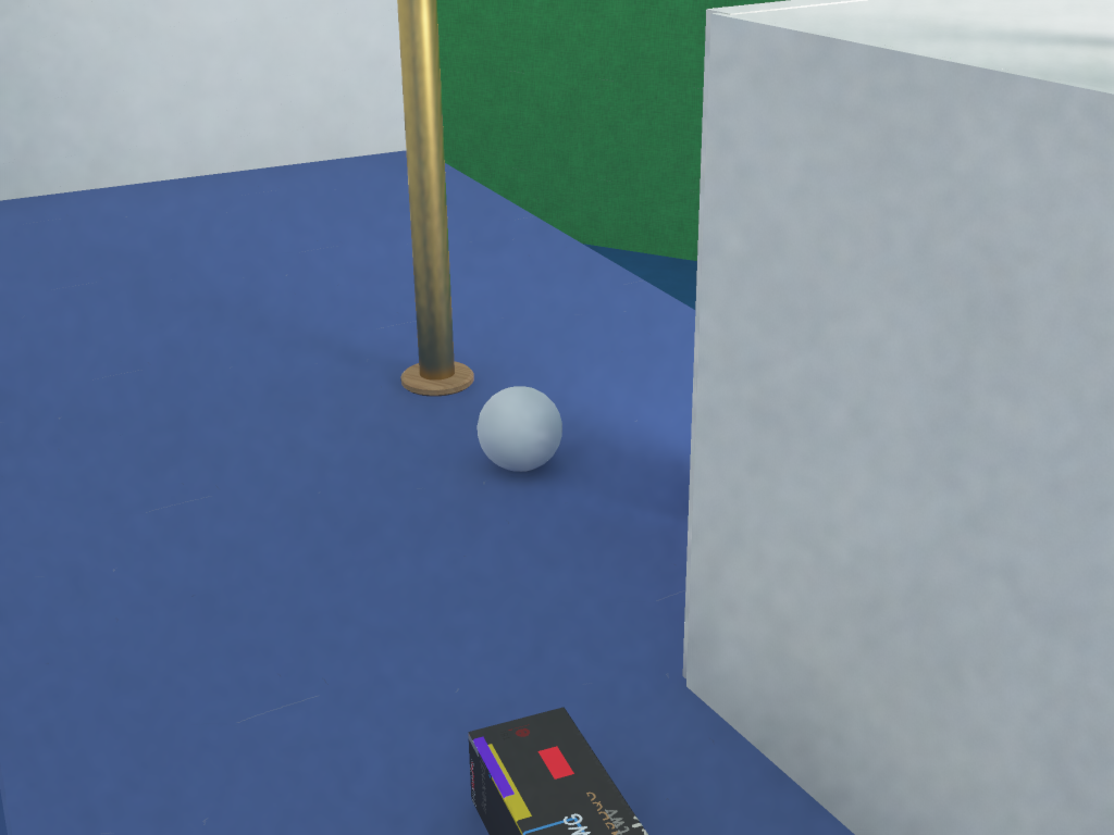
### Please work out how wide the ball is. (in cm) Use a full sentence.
In reality, the ball is 5.5 centimetres wide.

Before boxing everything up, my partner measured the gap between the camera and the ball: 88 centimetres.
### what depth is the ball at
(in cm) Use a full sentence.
The camera is separated from the ball by 88 centimetres.

